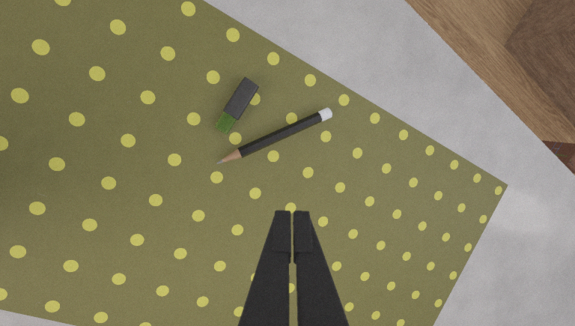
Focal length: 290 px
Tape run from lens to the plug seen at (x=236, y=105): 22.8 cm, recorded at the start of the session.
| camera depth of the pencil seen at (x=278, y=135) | 24.4 cm |
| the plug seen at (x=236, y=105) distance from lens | 22.8 cm |
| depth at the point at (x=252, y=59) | 23.6 cm |
